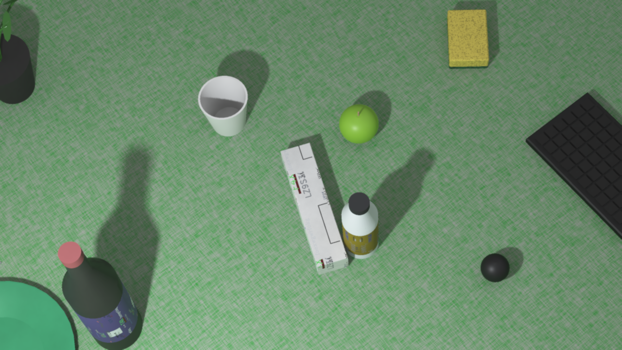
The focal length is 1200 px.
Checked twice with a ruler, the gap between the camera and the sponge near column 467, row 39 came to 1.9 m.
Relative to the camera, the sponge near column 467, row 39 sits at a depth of 1.9 m.
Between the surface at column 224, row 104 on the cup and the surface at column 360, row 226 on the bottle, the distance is 0.3 m.
